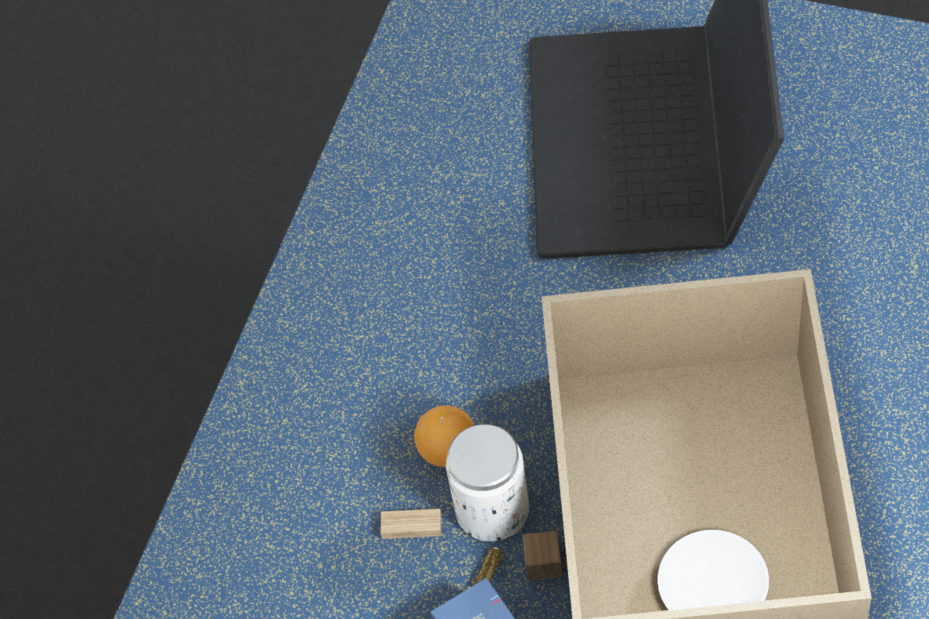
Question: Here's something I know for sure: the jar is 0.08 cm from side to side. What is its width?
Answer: It looks closer to 0.08 m, so I'd double-check that 0.08 cm.

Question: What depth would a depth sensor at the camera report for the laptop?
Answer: 2.57 m.

